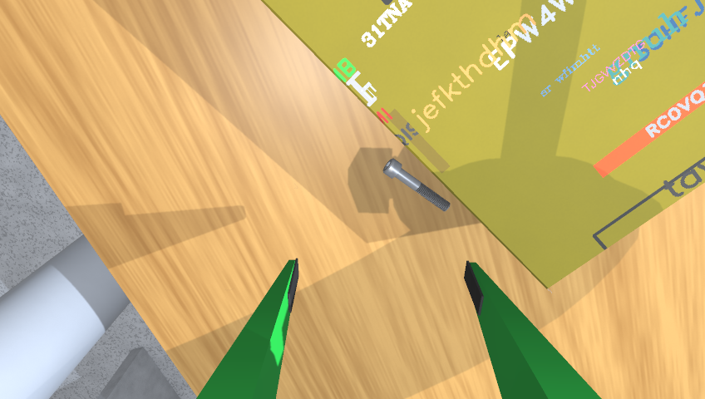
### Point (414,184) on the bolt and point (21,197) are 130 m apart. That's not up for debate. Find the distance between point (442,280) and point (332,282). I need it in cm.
about 6.7cm

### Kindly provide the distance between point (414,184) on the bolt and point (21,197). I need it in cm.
130 m can't be right. It looks like about 133.2cm.

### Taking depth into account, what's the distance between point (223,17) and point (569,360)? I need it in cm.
about 28.9cm

